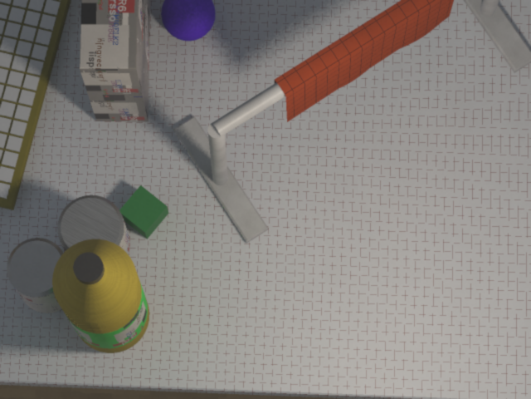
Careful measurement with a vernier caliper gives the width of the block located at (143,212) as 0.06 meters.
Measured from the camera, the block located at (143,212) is 2.85 meters away.
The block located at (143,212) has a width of 0.06 meters.
